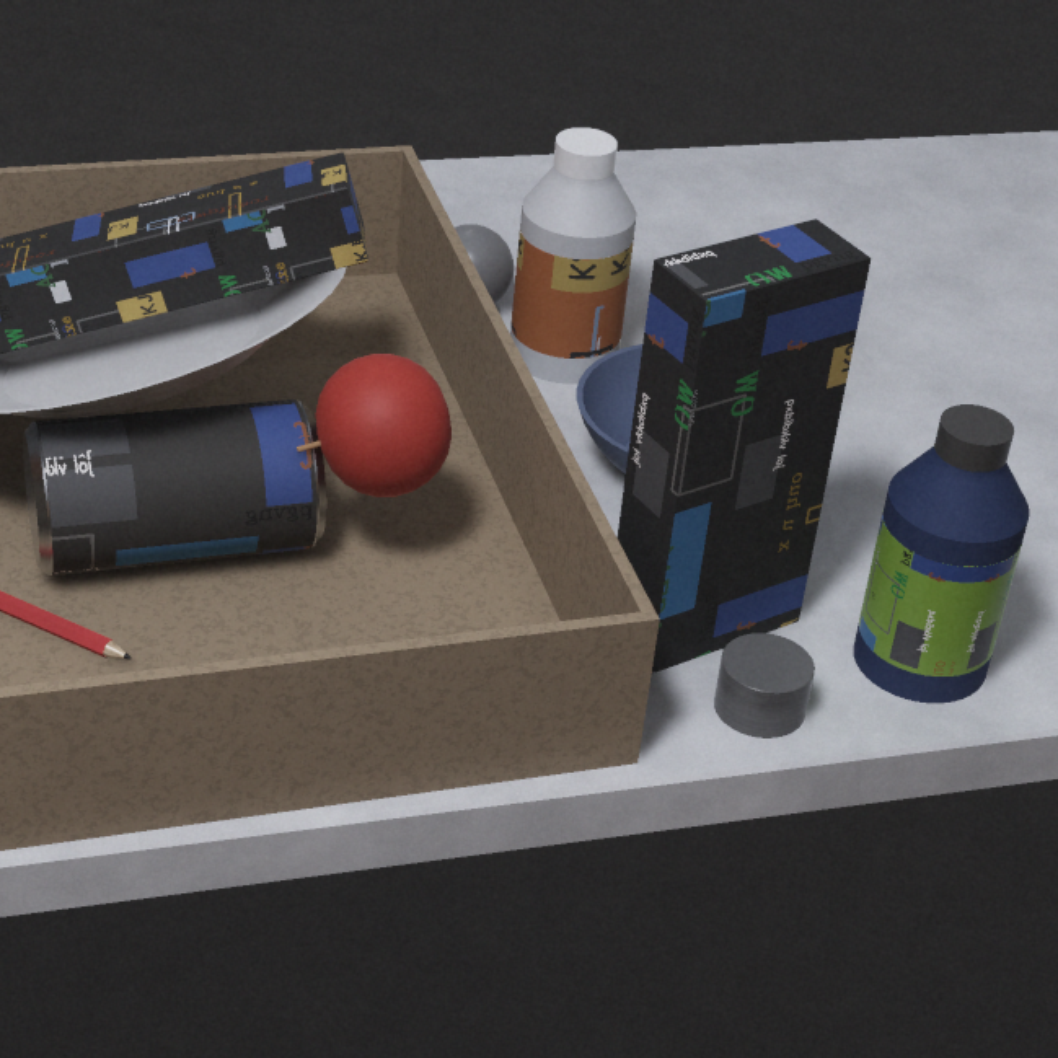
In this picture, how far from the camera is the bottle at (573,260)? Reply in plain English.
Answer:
108.9 centimeters or so.
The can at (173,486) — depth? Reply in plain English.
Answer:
Depth: 93.9 centimeters.
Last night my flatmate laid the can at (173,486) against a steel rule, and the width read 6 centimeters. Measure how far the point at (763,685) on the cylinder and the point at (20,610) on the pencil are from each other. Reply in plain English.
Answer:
I get 28.9 centimeters.
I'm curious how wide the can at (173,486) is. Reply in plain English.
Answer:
It's 6 centimeters.
